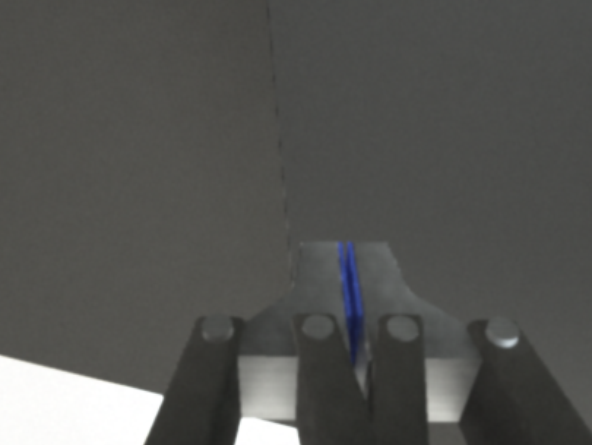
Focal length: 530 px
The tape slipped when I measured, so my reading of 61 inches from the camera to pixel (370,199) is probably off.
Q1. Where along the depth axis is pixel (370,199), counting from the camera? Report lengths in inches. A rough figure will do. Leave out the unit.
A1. 23

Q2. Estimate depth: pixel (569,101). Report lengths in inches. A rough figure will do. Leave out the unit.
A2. 17

